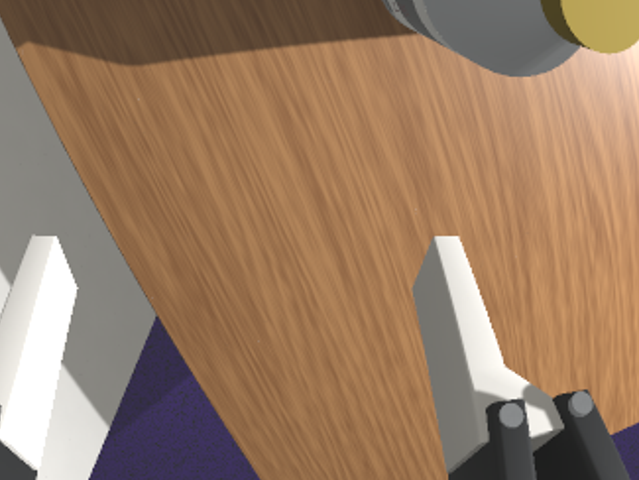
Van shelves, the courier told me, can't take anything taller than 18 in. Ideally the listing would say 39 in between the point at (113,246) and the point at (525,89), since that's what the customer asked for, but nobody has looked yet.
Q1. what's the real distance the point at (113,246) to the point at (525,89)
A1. 34 in

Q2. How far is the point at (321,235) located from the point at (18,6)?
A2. 10.1 in

